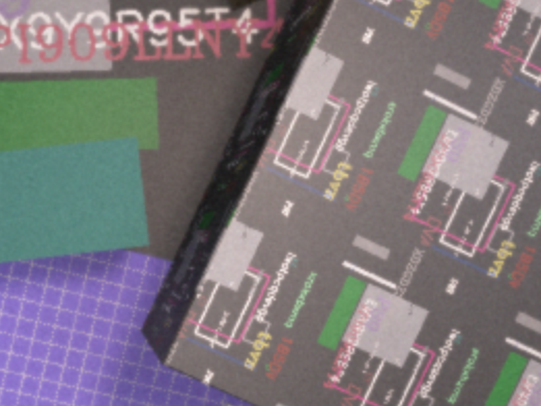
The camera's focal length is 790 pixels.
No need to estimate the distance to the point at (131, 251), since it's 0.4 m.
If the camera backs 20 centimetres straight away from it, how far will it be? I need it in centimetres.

60

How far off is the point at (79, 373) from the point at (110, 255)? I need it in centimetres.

6.3

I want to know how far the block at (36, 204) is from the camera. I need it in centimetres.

32.7

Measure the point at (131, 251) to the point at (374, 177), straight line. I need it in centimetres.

14.3

